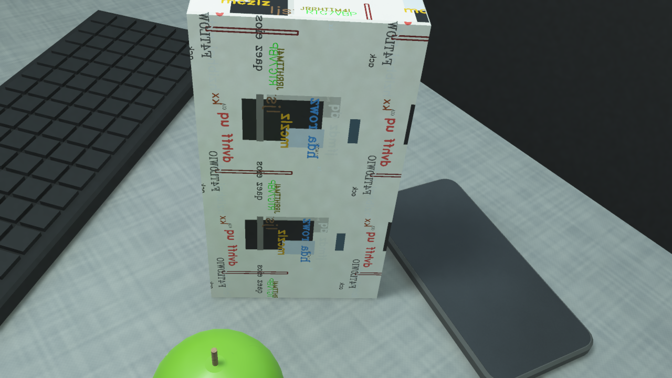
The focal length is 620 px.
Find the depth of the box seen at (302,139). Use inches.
11.2 inches

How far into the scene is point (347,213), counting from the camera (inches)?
12.5 inches

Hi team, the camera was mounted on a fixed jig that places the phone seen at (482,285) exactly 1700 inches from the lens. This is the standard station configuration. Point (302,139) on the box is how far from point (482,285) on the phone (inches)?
6.1 inches

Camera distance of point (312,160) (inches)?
11.5 inches

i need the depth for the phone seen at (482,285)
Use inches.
That 1700 inches doesn't fit this picture. I'd estimate 14.6 inches.

